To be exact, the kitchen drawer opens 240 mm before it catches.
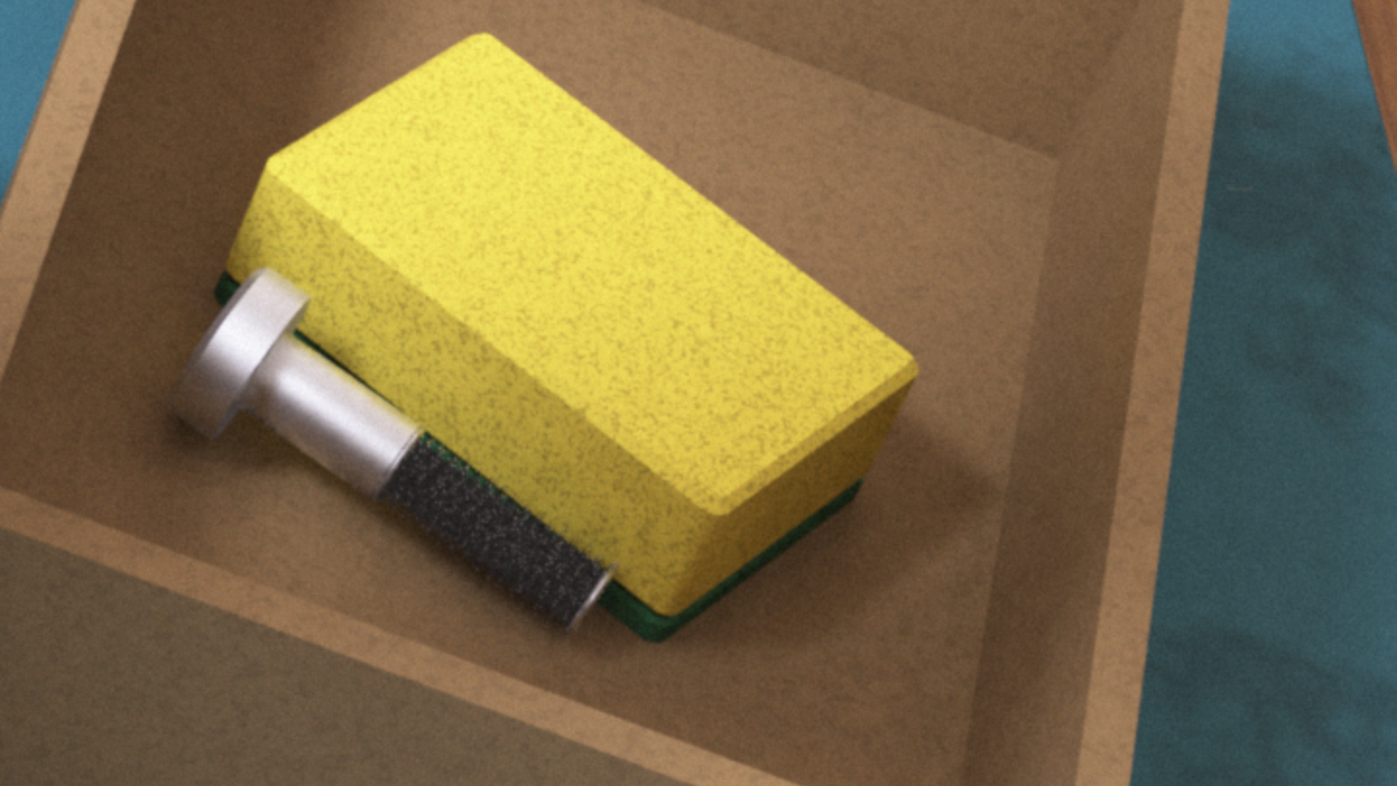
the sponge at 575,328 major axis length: 114 mm
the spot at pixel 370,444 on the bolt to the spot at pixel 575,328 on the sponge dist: 43 mm
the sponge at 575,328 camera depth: 1188 mm
